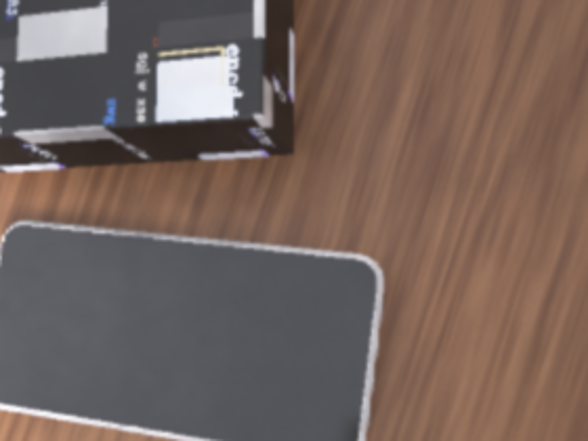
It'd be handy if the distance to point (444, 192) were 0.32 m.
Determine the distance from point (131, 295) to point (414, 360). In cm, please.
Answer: ~11 cm
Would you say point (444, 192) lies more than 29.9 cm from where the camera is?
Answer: No
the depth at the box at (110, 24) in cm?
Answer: ~23.1 cm
